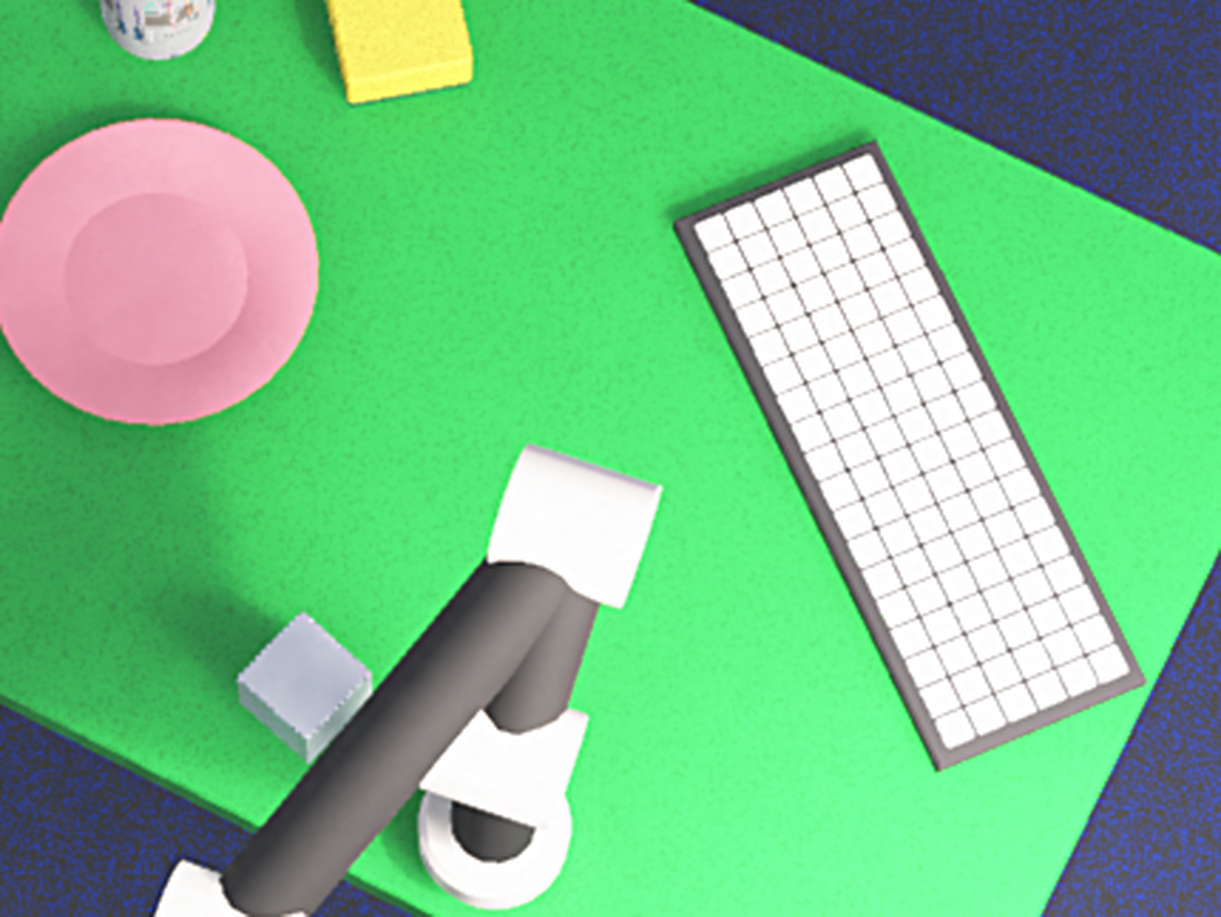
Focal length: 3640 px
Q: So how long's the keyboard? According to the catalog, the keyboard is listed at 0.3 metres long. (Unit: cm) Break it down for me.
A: True span = 30.0 cm (given)
So the length is 30.0 cm.
